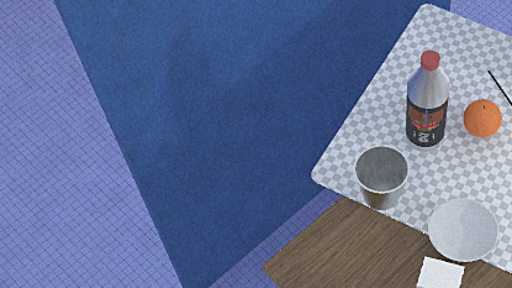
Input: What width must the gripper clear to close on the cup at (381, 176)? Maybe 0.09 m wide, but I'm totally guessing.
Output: 0.08 m
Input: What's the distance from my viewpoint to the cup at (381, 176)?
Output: 1.55 m
